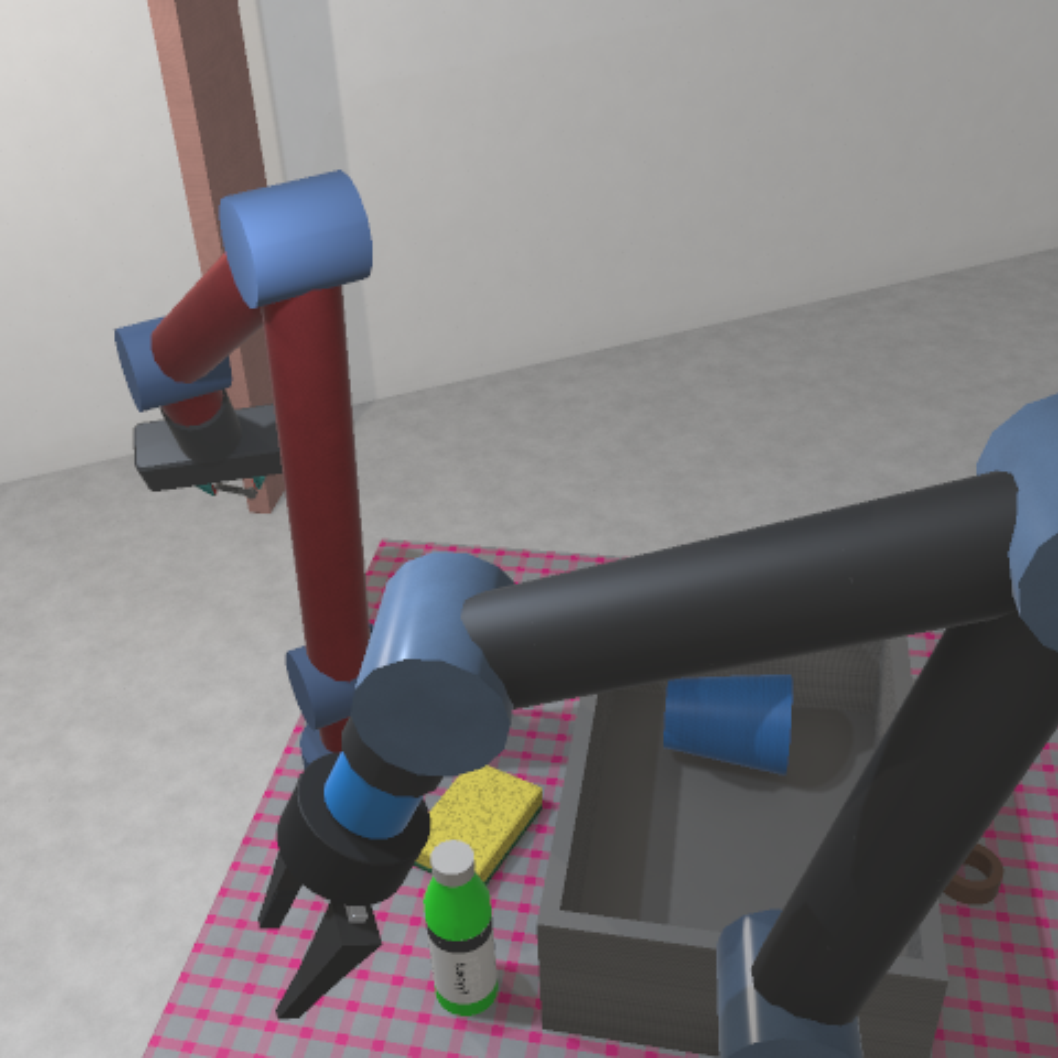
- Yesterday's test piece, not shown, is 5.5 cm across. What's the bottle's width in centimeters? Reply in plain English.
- I'd estimate 4.5 cm.
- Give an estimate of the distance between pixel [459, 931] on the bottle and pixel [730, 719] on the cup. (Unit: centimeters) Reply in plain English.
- The distance is about 32 cm.
